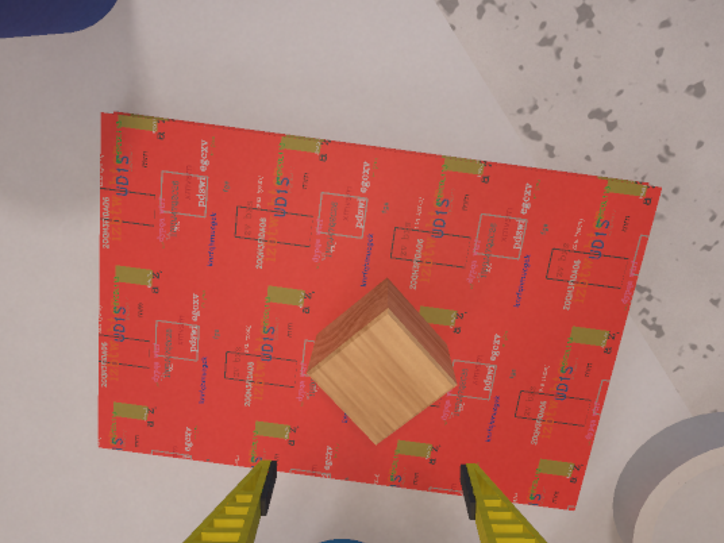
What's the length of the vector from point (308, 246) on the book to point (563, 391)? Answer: 12.4 cm
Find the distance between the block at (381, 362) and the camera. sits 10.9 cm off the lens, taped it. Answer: 10.9 cm
